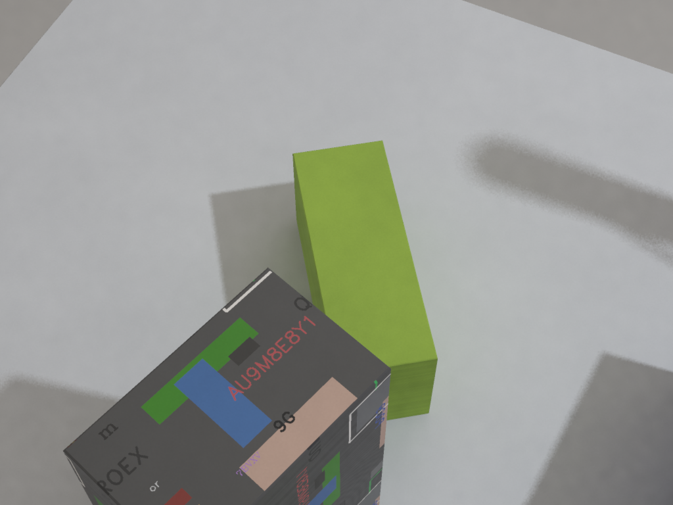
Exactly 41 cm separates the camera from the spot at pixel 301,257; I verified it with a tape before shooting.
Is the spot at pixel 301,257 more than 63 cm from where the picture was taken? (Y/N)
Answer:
N.
